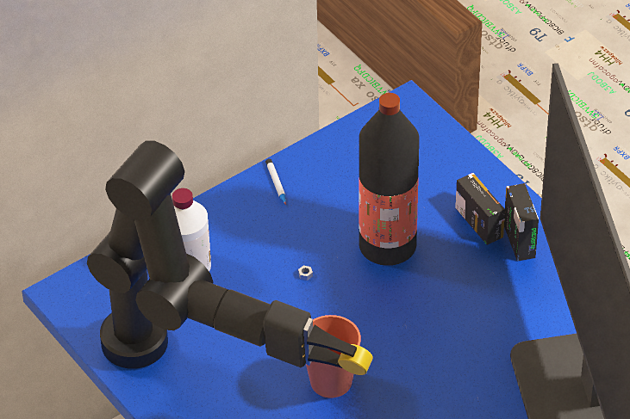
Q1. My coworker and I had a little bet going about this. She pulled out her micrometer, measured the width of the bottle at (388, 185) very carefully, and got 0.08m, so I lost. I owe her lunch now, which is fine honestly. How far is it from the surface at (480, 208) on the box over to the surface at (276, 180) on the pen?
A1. 0.31m

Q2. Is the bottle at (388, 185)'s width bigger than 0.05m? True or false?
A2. true

